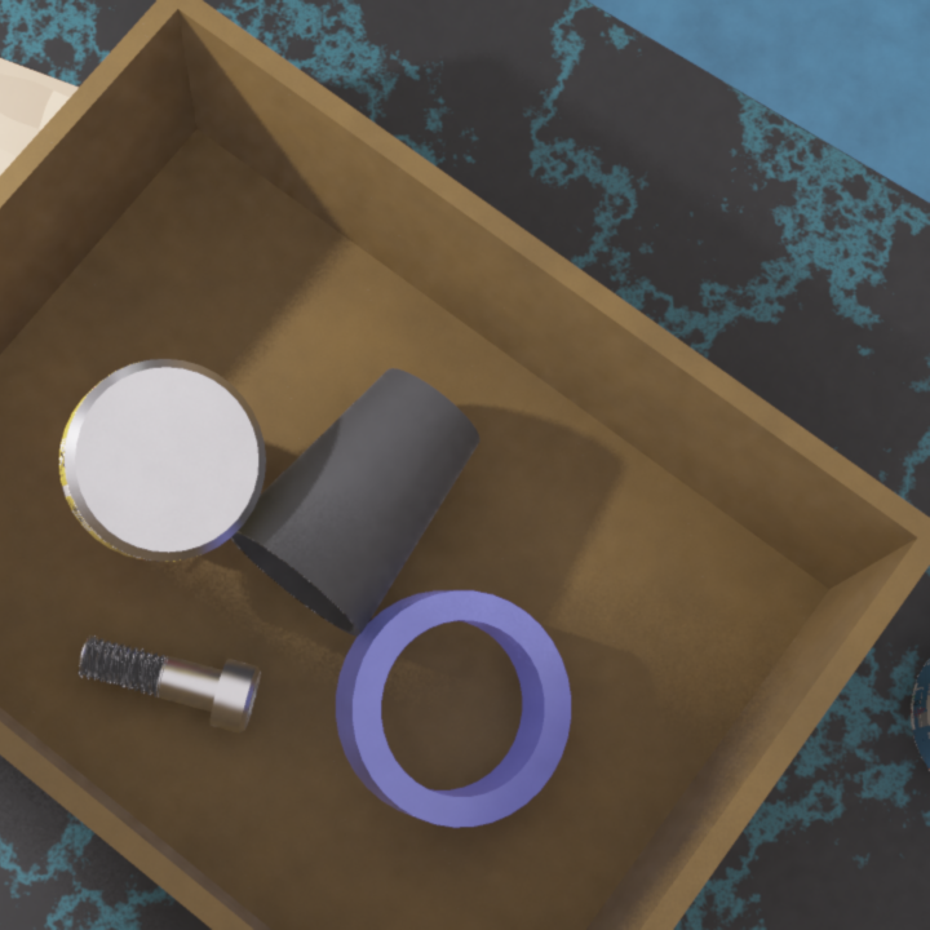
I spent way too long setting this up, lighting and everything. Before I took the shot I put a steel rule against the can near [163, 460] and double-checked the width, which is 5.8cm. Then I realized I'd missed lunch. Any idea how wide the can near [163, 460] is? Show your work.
Real size = 5.8 cm (as stated)
There's nothing to calculate: the width is 5.8 cm.
